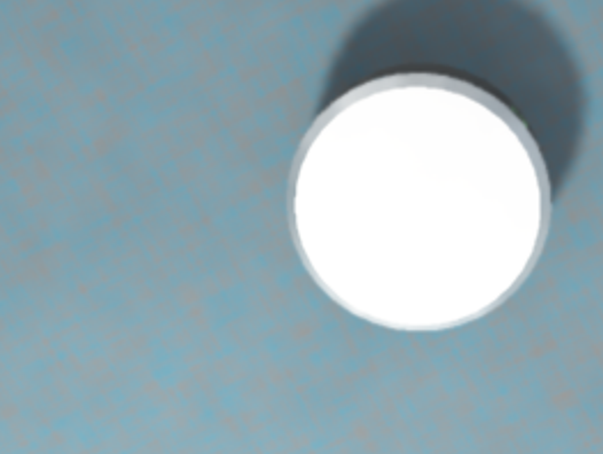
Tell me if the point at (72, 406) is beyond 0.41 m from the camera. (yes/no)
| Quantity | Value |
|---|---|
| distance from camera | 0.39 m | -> no
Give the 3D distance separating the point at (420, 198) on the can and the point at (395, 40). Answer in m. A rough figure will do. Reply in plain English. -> It comes to 0.05 m.
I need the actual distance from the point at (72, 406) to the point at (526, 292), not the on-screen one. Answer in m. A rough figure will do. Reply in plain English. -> I get 0.16 m.
